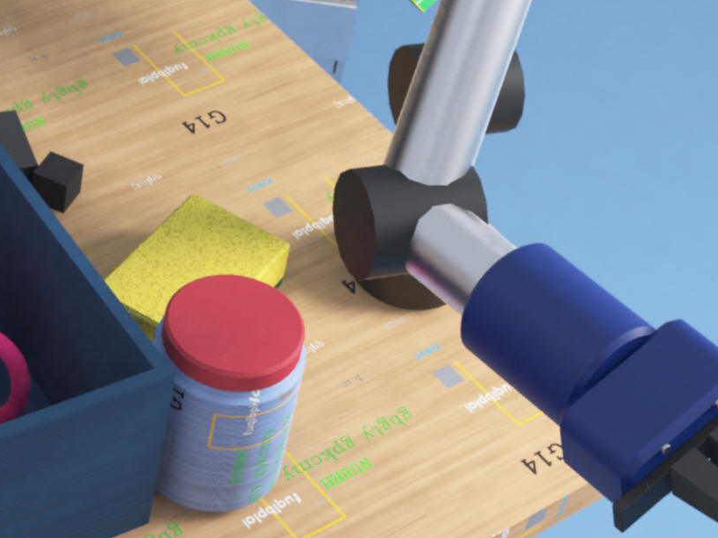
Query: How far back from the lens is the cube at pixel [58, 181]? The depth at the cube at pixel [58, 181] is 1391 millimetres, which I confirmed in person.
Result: The camera is 1391 millimetres from the cube at pixel [58, 181].
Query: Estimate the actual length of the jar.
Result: 129 millimetres.
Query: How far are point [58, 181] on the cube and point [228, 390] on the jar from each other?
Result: 260 millimetres
